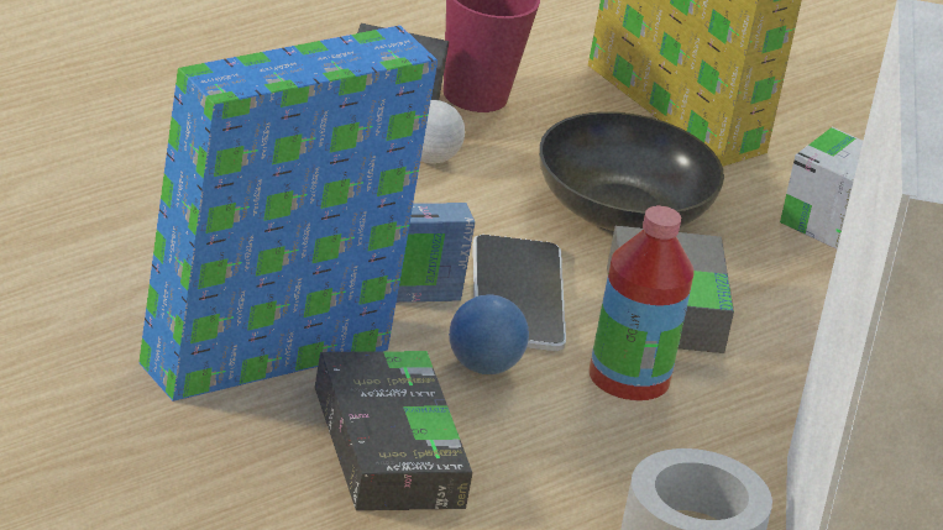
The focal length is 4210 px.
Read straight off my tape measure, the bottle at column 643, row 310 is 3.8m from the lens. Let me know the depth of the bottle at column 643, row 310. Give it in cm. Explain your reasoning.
Depth ≈ 380.0 cm, as given
There's nothing to calculate: the depth is 380.0 cm.
